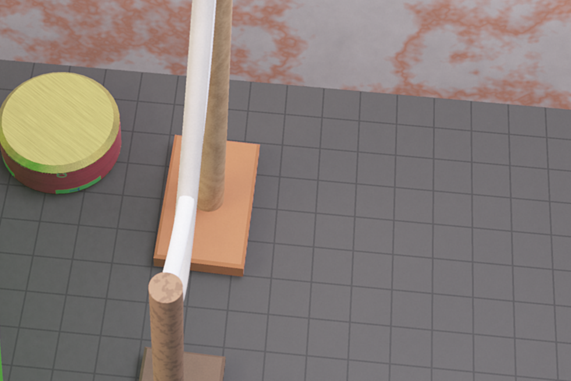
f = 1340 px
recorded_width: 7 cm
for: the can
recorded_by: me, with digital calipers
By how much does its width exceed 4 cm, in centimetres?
3 cm
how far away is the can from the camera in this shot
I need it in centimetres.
Approx. 77 cm
